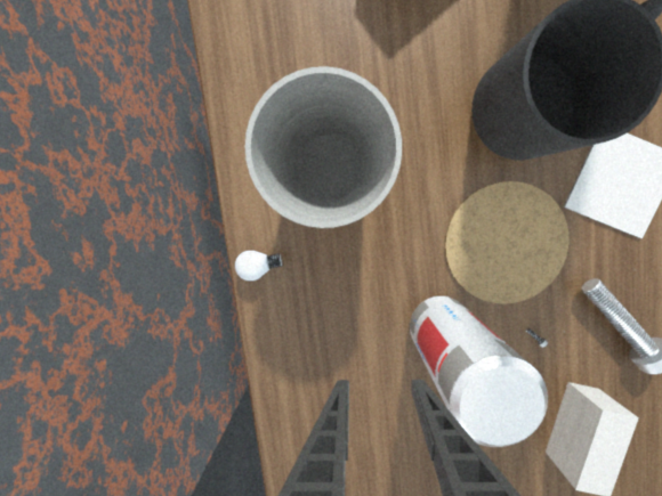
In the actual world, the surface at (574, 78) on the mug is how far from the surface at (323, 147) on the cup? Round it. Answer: Approx. 8 in.
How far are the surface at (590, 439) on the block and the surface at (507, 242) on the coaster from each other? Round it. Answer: Approx. 7 in.
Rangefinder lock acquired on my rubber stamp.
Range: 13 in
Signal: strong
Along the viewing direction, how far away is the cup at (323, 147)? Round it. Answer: Approx. 12 in.
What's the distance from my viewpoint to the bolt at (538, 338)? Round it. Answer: Approx. 13 in.
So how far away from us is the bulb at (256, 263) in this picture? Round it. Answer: Approx. 12 in.
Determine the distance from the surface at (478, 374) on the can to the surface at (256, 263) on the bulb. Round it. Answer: Approx. 7 in.
